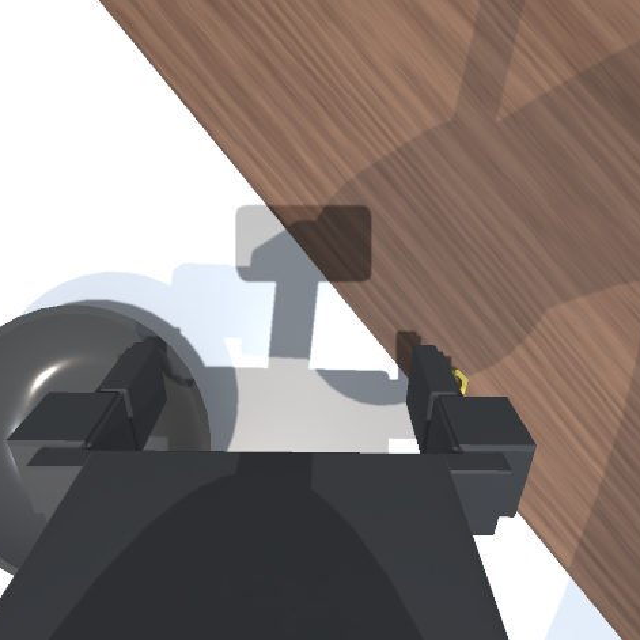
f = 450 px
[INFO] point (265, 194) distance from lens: 0.18 m
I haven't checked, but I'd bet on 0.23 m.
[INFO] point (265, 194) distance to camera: 0.18 m
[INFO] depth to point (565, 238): 0.17 m
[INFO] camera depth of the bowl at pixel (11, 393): 0.17 m
